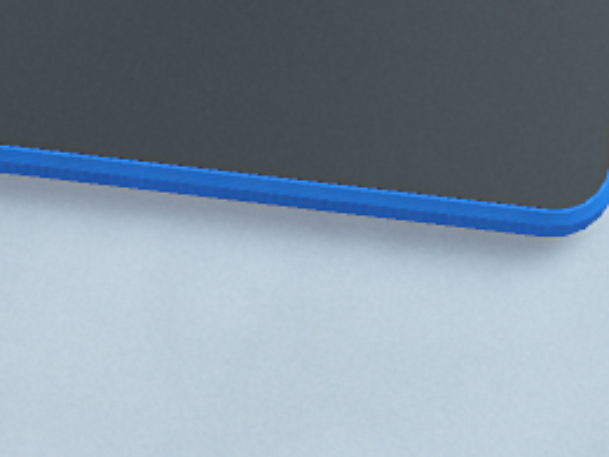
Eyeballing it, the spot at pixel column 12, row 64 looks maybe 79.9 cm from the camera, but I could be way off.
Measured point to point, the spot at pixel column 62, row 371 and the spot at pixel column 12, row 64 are 4.7 cm apart.
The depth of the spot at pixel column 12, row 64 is 40.7 cm.
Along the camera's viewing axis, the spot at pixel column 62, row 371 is 39.9 cm out.
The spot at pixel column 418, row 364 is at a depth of 40.3 cm.
